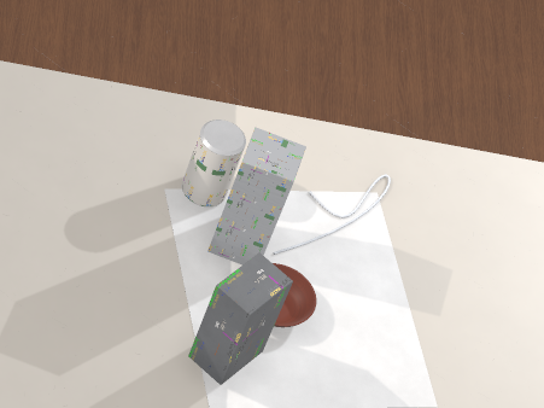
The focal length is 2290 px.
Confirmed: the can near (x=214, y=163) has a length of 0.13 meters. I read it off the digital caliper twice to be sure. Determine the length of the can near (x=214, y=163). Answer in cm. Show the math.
Real span = 13.0 cm (from the question)
No estimate is needed, so the answer is 13.0 cm.
